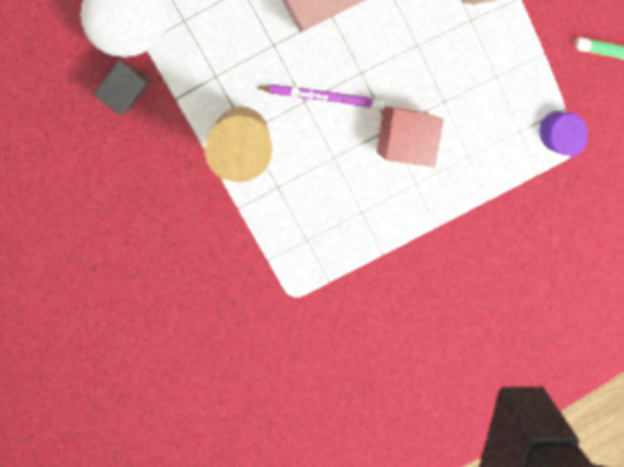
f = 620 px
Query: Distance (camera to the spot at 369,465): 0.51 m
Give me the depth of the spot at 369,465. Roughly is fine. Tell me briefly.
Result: 0.51 m from the camera.
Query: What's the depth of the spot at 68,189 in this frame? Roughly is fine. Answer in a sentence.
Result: The depth is 0.42 m.
